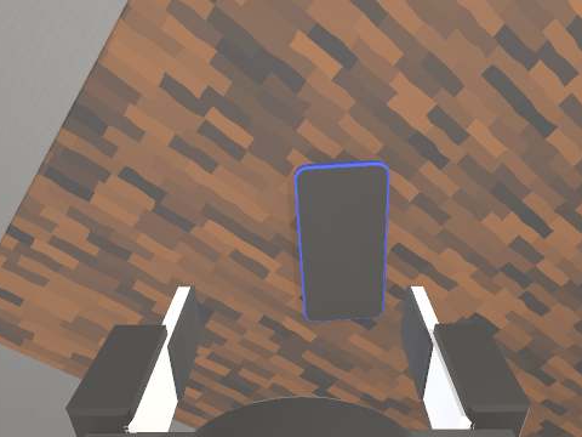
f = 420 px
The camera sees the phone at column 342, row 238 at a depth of 0.35 m.
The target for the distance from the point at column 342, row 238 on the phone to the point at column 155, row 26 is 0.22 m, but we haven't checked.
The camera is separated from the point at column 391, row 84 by 0.3 m.
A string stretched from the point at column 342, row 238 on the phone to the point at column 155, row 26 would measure 0.21 m.
